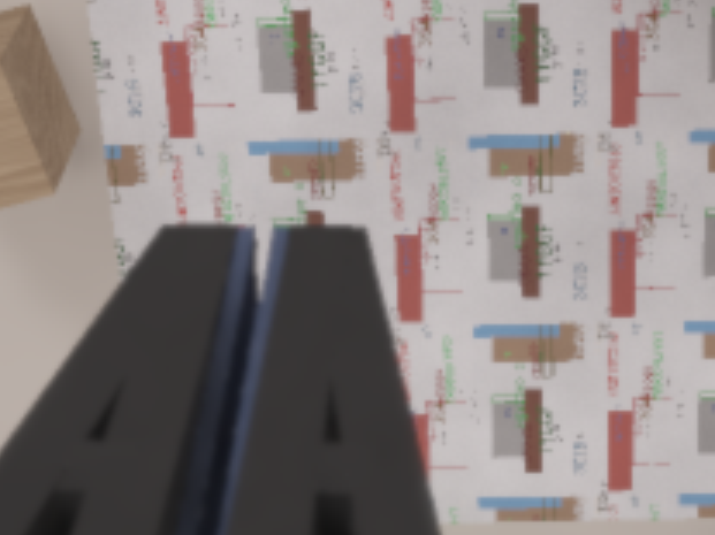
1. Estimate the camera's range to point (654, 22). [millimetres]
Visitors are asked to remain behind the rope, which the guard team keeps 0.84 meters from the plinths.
489
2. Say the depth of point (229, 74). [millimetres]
502
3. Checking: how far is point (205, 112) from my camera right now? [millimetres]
508
